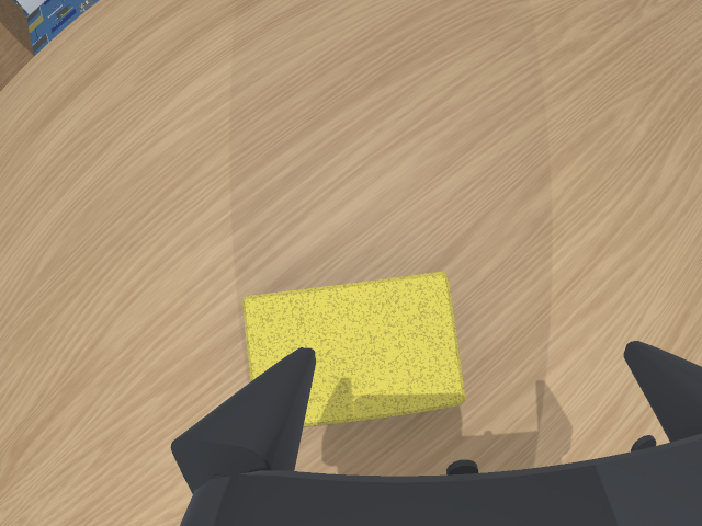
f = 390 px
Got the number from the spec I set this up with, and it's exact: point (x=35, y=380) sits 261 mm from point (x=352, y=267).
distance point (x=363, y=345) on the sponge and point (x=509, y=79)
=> 217 mm
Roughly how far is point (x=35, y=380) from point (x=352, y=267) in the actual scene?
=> 261 mm
